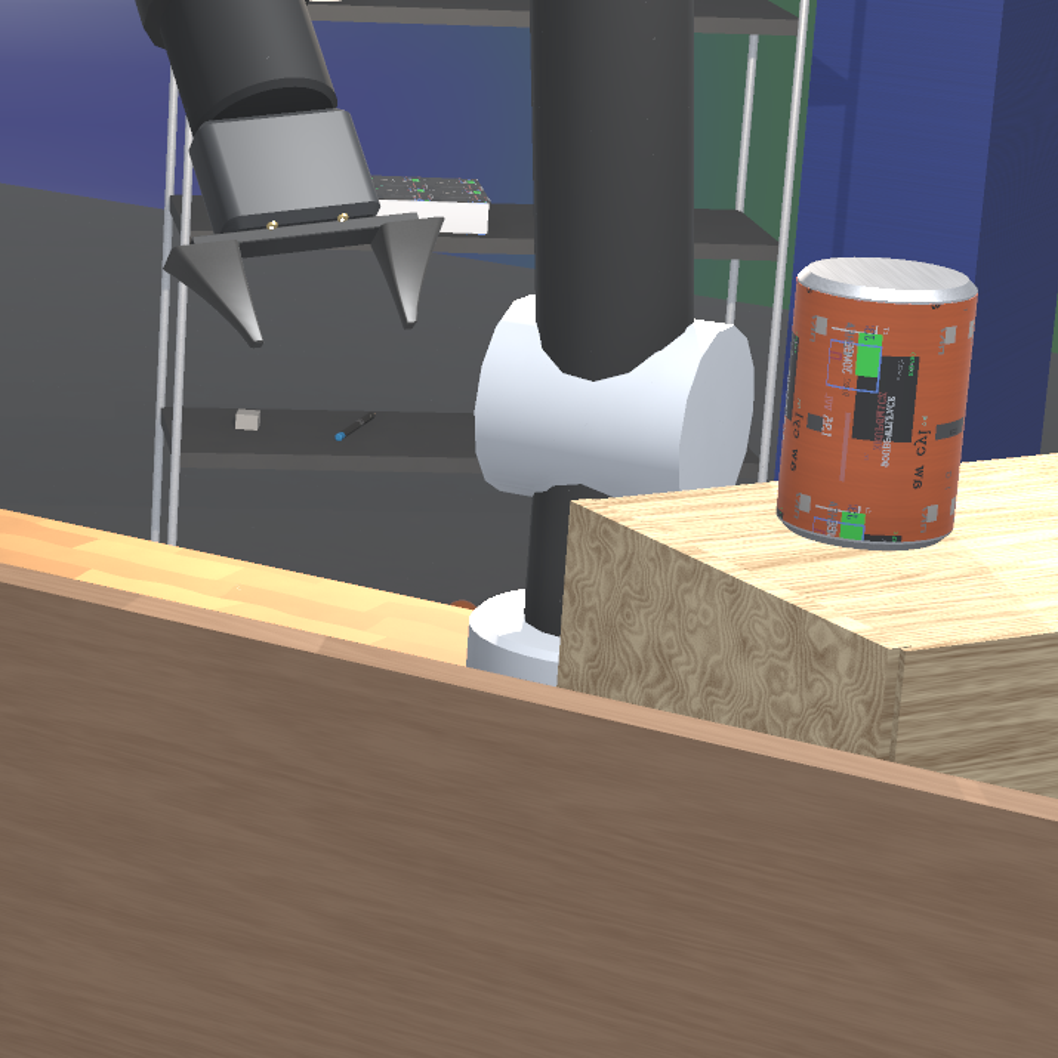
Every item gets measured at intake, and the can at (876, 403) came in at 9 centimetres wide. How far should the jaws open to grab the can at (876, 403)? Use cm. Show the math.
True size = 9.0 cm (given)
Answer: 9.0 cm
